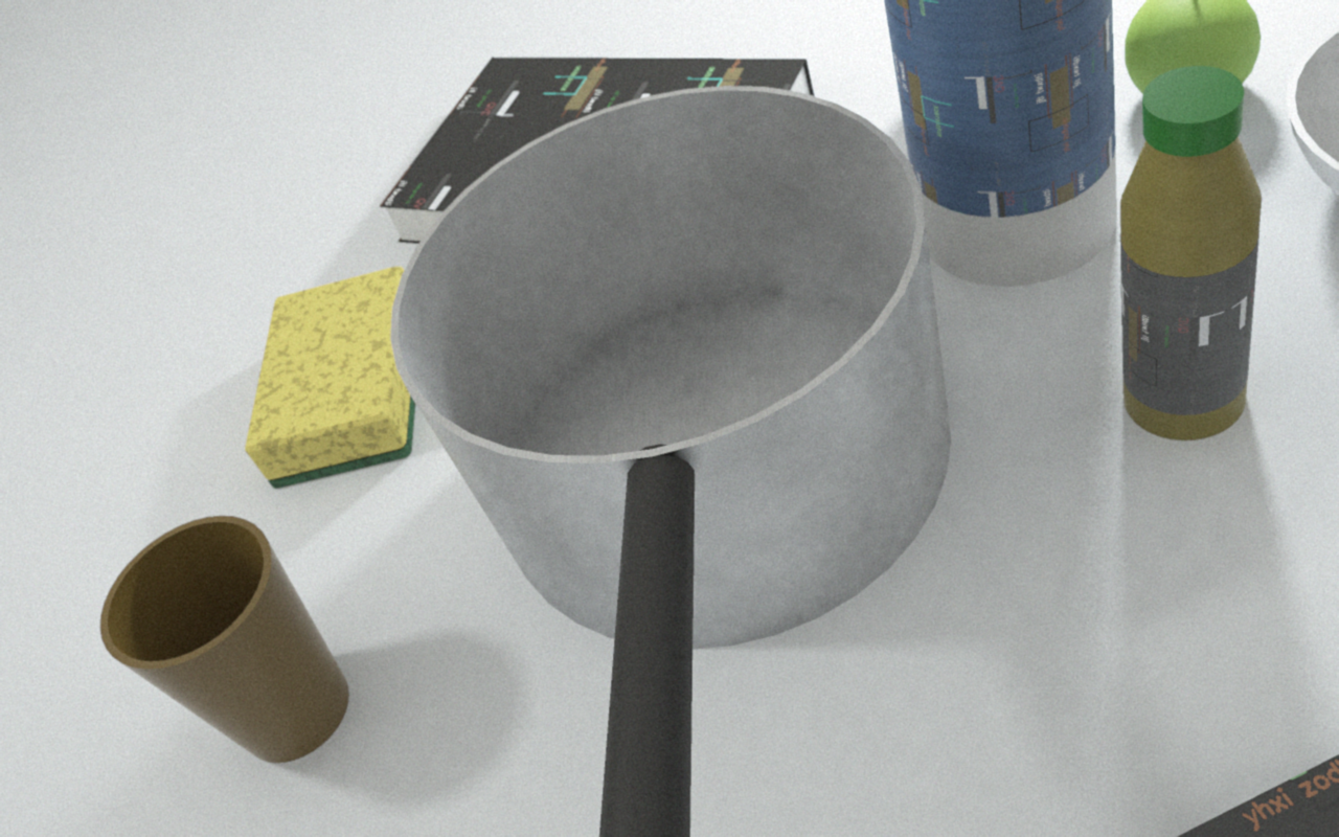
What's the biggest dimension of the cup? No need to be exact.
0.1 m
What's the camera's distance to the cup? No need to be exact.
0.47 m
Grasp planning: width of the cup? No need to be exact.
0.06 m
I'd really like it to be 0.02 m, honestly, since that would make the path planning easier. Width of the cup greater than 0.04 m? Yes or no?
yes
